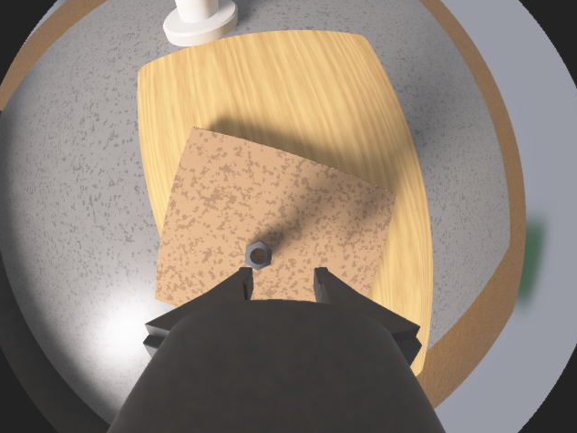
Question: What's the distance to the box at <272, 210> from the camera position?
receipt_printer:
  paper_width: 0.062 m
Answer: roughly 0.15 m

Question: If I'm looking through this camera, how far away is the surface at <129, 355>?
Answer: roughly 0.15 m

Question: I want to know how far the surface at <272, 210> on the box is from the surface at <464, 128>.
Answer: roughly 0.37 m

